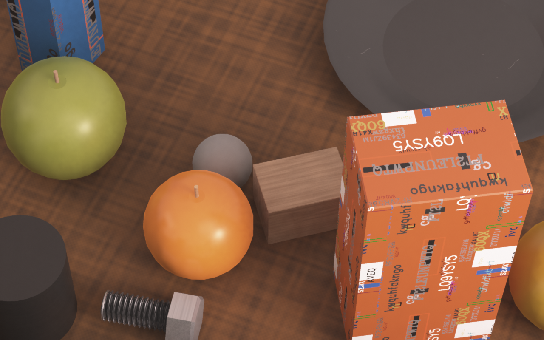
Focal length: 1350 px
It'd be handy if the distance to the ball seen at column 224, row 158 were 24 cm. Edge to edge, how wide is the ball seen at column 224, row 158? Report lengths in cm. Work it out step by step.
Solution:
Depth ~ 88.5 cm
Opposite edges: (197, 146), (252, 167)
Apparent size = sqrt((252 - 197)**2 + (167 - 146)**2) = 59 px
Actual size = depth * apparent size / focal length = 88.5 * 59 / 1350 = 3.9 cm
